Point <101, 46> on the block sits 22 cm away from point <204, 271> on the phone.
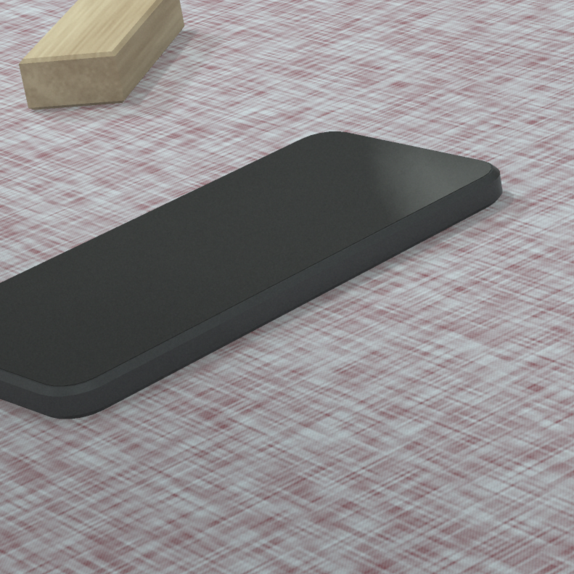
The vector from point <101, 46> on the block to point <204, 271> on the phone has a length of 22 cm.
